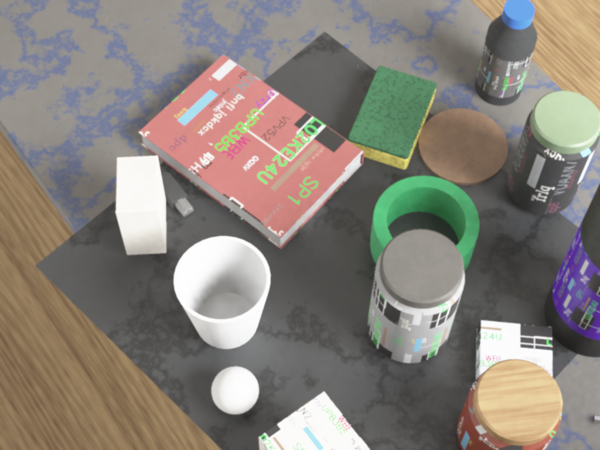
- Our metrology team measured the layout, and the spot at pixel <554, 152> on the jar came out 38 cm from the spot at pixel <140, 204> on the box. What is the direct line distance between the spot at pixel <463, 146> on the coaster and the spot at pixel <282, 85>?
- 20.3 cm.
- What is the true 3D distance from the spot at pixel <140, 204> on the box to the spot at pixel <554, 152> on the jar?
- 38 cm.
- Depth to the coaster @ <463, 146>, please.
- 115.9 cm.
